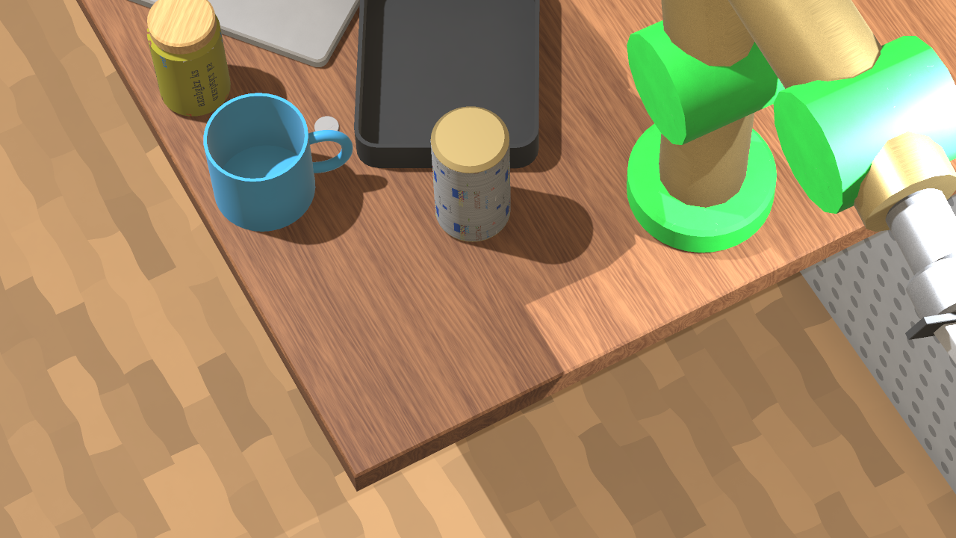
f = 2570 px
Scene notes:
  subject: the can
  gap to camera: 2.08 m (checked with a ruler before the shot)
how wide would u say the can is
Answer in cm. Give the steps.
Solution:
Distance = 208.0 cm (your figure)
Opposite edges: (433, 175), (510, 172)
Apparent span = √((510 − 433)² + (175 − 172)²) = 77 px
True span = distance × apparent span / focal length = 208.0 × 77 / 2570 = 6.2 cm
